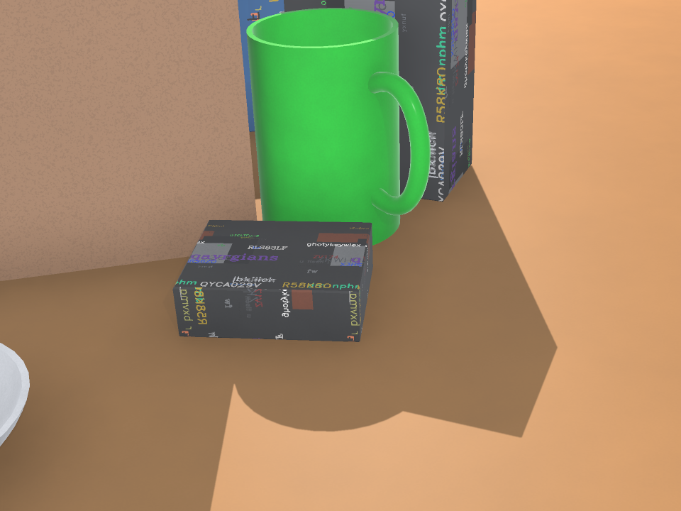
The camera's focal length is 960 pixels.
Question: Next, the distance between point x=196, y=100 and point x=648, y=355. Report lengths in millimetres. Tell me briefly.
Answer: Just about 250 millimeters.

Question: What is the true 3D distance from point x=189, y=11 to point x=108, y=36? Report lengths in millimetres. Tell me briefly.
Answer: Straight line: 41 millimeters.

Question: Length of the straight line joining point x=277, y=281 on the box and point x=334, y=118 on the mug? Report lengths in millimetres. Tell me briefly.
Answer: 96 millimeters

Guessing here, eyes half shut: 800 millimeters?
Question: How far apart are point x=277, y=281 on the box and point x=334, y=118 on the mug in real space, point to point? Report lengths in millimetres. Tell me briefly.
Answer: About 96 millimeters, straight-line.

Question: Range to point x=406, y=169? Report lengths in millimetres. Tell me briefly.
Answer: 573 millimeters from the camera.

